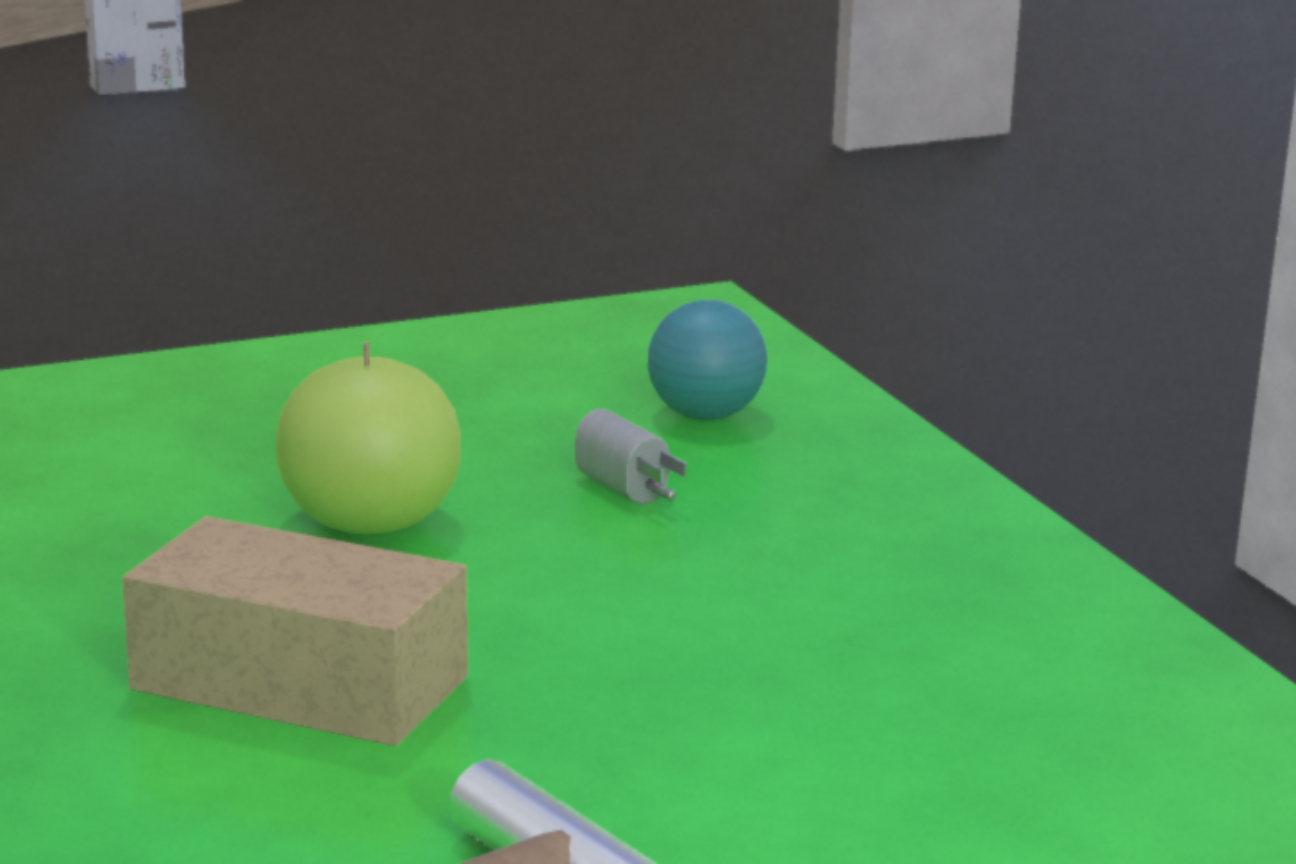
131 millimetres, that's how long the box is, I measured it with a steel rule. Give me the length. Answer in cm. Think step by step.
True span ≈ 13.1 cm (your figure)
No estimate is needed, so the answer is 13.1 cm.
